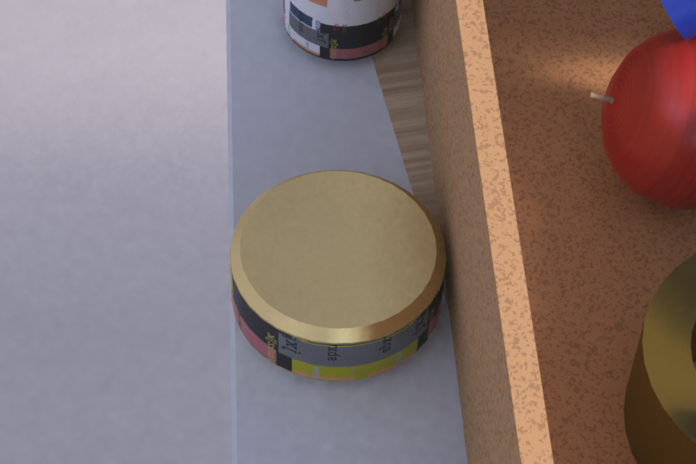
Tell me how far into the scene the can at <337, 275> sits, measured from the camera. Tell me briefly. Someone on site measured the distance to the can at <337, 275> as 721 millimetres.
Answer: The camera is 721 millimetres from the can at <337, 275>.
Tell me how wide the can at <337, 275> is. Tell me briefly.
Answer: 83 millimetres wide.
